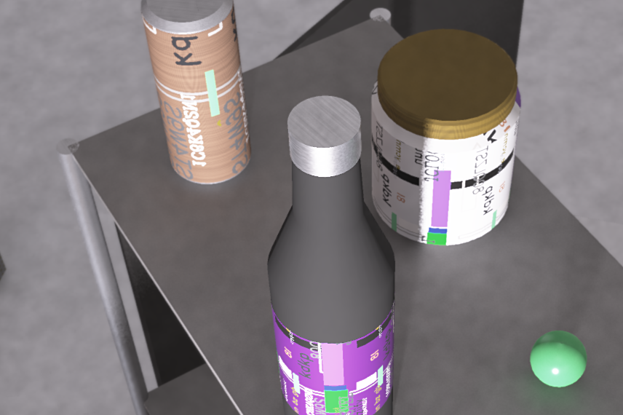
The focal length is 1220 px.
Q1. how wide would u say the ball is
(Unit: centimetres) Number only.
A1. 3.1

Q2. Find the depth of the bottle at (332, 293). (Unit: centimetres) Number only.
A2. 54.7

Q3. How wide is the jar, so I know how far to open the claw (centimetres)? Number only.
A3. 8.4

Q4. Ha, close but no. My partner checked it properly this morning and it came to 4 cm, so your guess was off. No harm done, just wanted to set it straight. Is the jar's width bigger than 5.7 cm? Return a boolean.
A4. False

